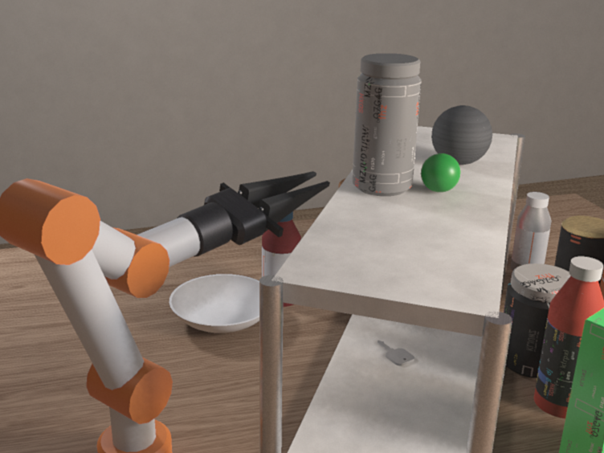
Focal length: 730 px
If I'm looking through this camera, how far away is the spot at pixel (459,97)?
Approximately 362.1 centimetres.

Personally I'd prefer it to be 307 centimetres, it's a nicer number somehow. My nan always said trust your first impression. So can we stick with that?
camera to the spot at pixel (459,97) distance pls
About 362.1 centimetres.

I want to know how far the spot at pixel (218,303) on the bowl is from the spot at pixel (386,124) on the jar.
~39.5 centimetres

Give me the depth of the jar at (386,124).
I'd estimate 70.8 centimetres.

